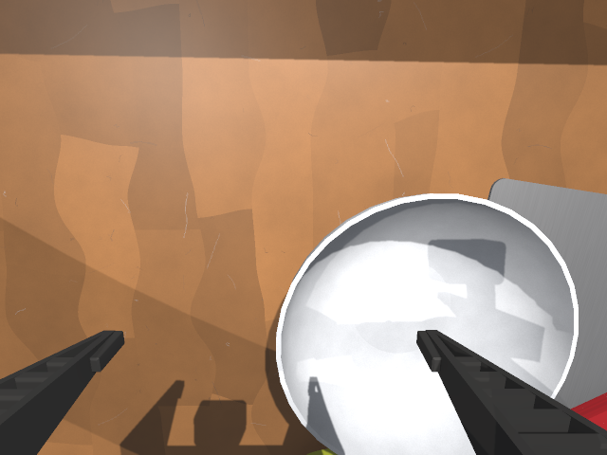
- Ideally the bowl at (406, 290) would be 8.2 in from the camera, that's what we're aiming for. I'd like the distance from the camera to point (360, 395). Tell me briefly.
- Estimated at 11 in.
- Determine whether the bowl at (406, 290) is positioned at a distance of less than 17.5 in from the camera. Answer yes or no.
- yes
